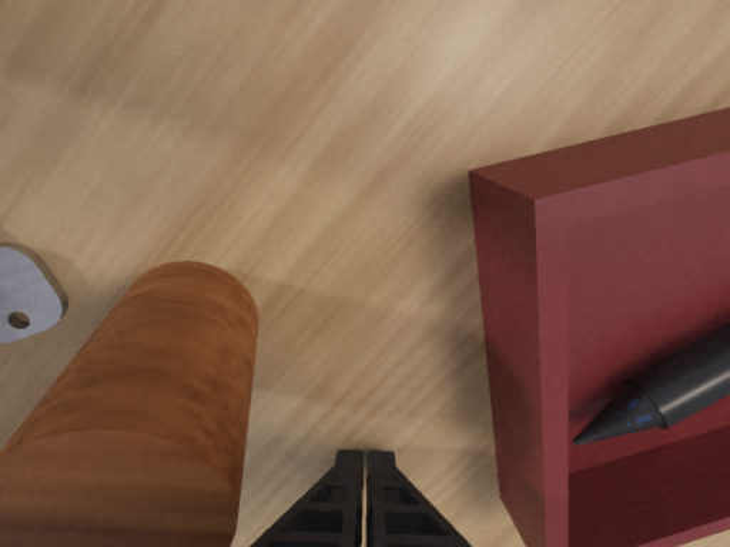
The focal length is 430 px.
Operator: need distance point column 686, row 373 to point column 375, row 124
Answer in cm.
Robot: About 10.1 cm.
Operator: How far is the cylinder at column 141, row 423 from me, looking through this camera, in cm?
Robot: About 4.9 cm.
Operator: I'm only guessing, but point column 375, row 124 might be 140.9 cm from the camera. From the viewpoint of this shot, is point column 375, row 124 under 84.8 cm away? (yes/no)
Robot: Yes.
